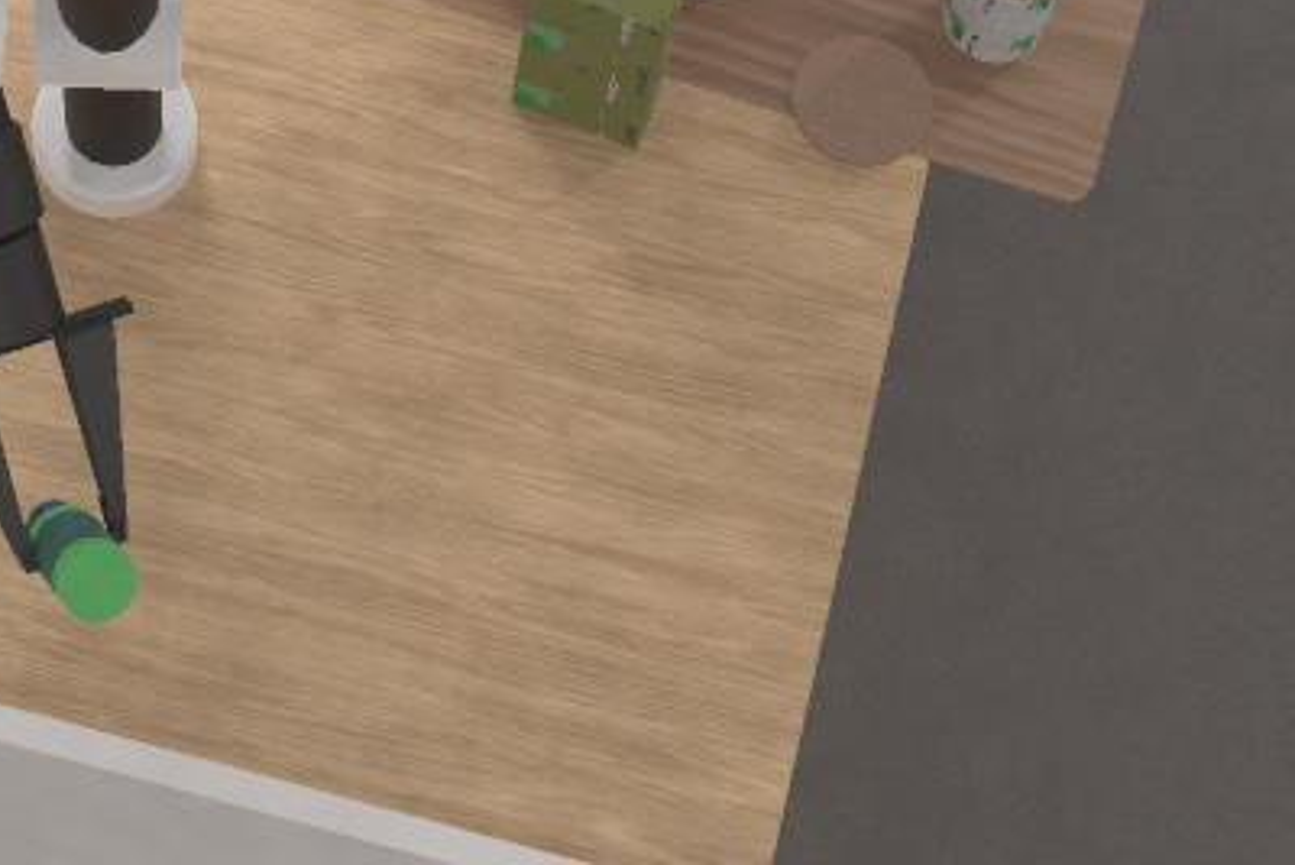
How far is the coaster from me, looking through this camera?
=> 2.65 meters
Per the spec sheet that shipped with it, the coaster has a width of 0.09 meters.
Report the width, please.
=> 0.09 meters
